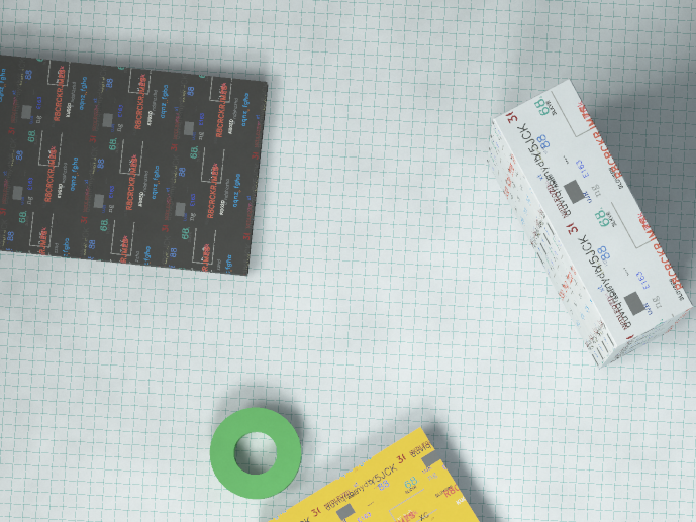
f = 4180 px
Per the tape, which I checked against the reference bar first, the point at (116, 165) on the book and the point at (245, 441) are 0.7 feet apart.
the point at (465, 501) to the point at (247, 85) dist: 1.1 feet
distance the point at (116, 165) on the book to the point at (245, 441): 0.7 feet
